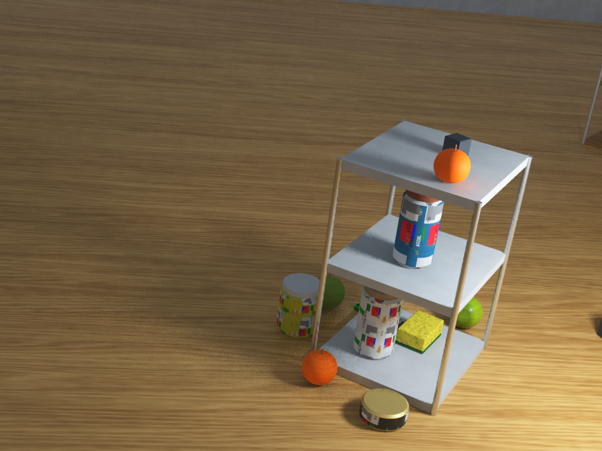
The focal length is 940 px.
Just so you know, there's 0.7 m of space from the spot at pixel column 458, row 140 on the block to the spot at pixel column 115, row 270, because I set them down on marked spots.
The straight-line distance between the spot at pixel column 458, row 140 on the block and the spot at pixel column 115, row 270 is 0.7 m.
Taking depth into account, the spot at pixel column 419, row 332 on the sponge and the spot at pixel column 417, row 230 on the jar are 0.2 m apart.
